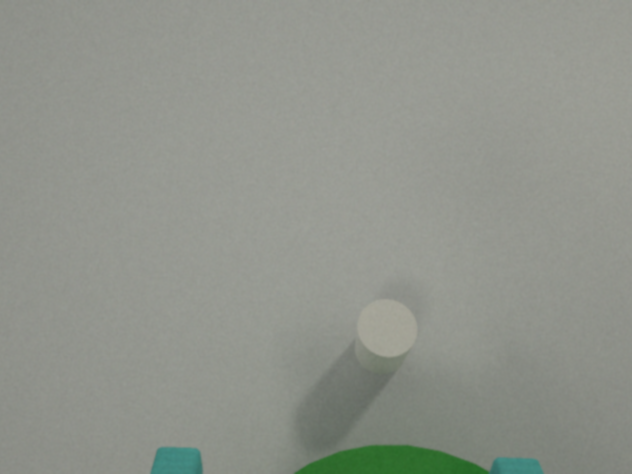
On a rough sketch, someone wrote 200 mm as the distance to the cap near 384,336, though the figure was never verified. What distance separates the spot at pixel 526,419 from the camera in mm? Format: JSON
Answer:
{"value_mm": 172}
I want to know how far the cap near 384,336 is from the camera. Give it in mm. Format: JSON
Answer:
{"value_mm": 157}
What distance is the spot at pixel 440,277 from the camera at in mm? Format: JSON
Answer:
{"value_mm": 195}
